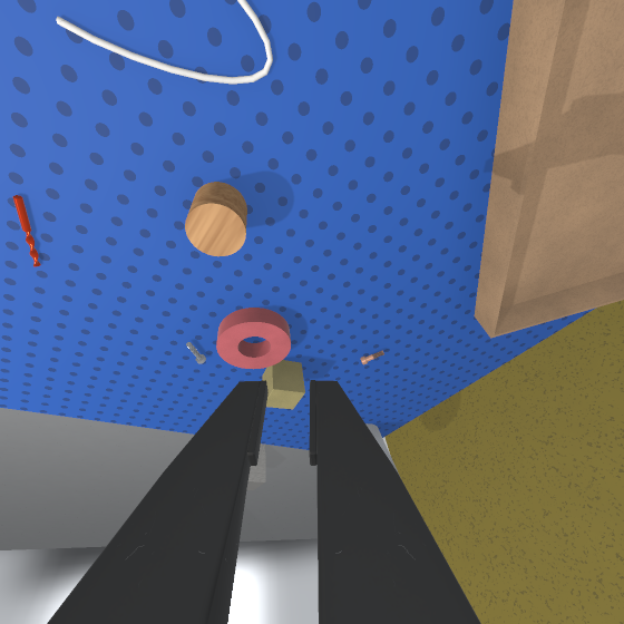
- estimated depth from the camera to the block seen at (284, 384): 31.6 centimetres
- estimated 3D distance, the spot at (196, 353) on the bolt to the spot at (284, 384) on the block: 9.7 centimetres
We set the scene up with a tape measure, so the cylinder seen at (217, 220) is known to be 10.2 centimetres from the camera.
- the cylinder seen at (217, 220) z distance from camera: 10.2 centimetres
